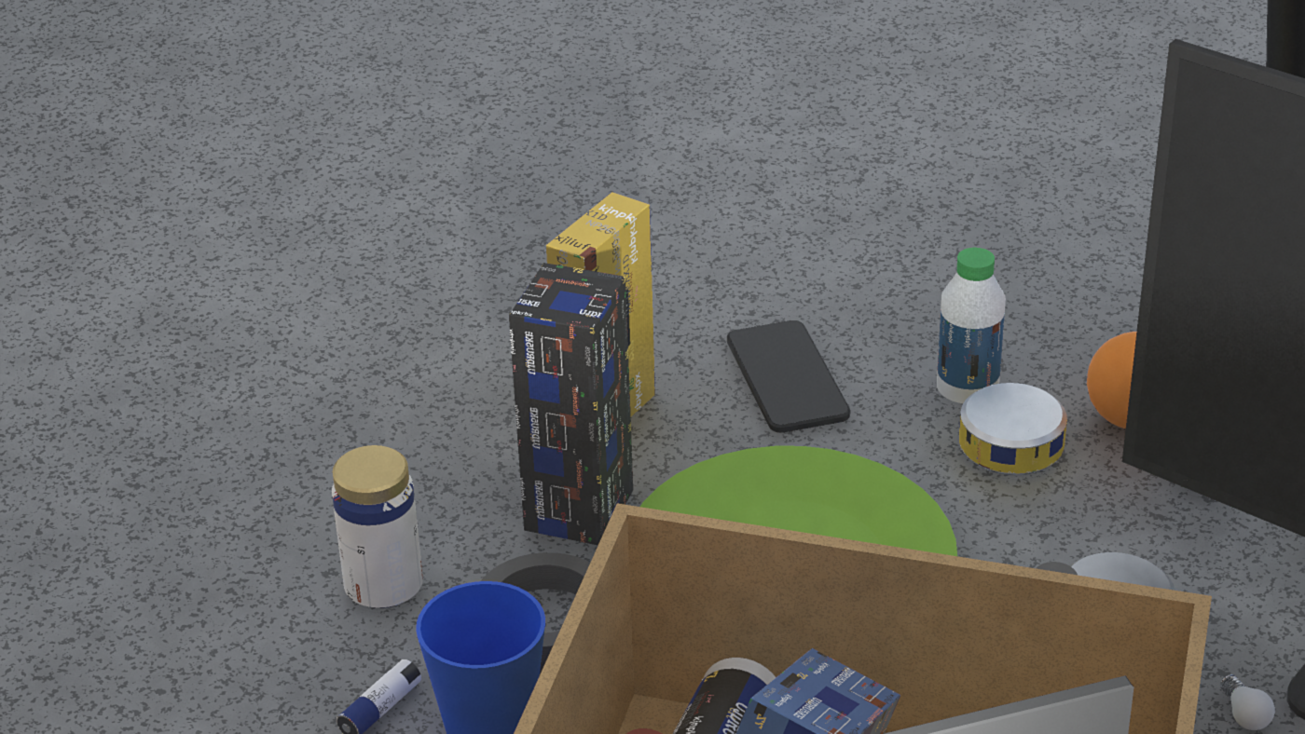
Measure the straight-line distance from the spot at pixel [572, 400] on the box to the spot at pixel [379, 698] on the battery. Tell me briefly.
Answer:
0.26 metres or so.
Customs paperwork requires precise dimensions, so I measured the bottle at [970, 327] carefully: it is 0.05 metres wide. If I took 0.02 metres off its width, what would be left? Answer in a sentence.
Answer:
Going by the figure you gave, it's 0.03 metres.
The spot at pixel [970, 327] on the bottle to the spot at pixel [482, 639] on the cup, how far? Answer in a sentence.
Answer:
It comes to 0.49 metres.
